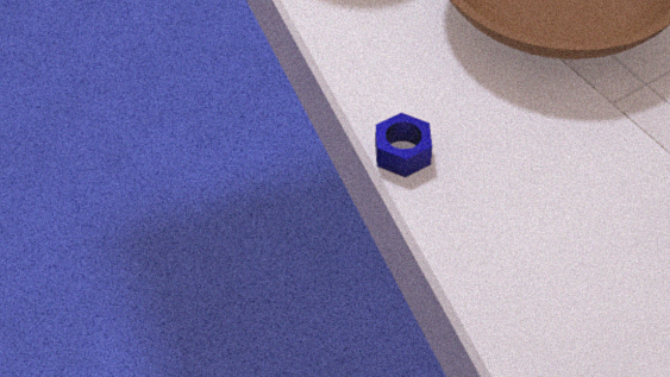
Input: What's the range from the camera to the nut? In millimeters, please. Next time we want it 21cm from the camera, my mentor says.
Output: 383 mm
